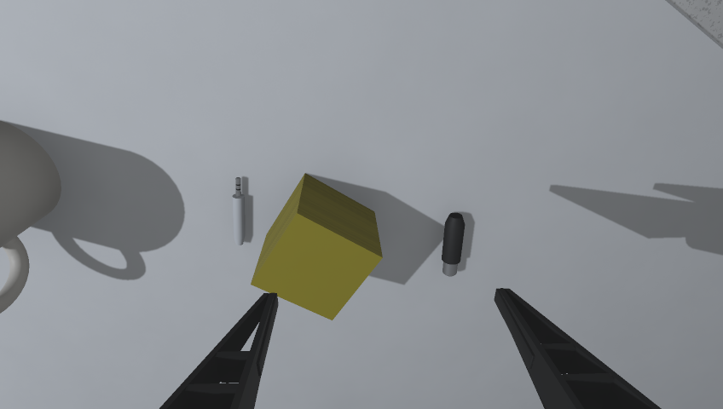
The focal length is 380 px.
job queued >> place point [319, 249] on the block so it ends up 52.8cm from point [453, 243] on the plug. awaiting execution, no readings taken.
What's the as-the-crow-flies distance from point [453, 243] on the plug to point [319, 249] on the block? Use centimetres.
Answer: 11
